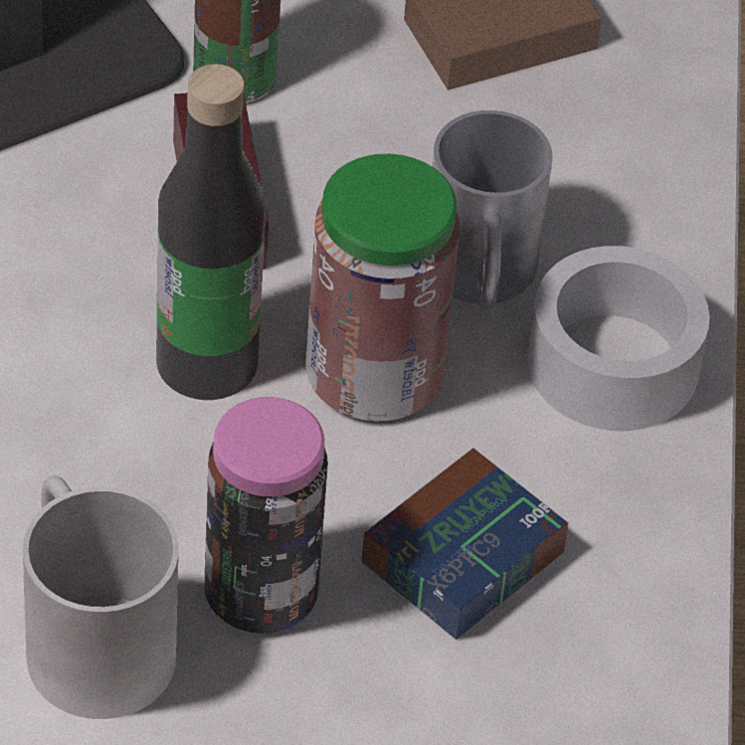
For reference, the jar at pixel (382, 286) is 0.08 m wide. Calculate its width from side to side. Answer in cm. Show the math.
Actual span ≈ 8.0 cm, as given
There's nothing to calculate: the width is 8.0 cm.
